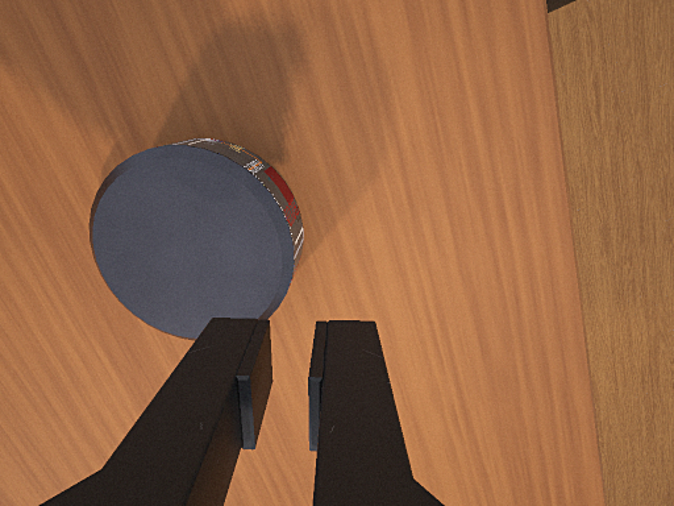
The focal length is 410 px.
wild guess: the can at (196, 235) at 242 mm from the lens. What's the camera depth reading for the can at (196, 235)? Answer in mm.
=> 161
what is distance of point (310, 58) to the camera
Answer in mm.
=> 168
